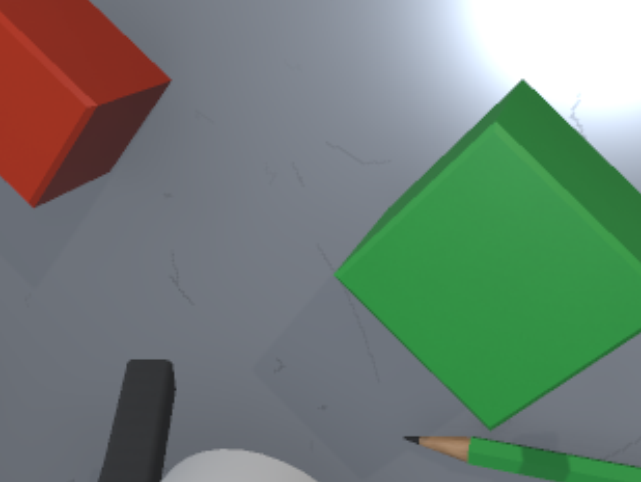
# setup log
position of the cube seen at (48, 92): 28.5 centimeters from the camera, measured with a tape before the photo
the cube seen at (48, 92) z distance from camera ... 28.5 centimeters
